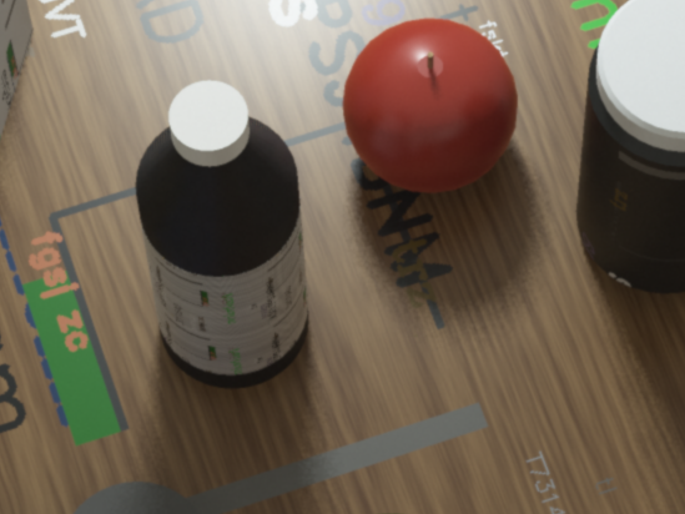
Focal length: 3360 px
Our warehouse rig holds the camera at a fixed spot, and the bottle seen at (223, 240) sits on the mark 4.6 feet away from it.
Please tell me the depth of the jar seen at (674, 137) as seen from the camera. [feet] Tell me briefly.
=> Depth: 4.6 feet.
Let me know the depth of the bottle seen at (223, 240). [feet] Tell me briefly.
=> 4.6 feet, going by the figure you gave.
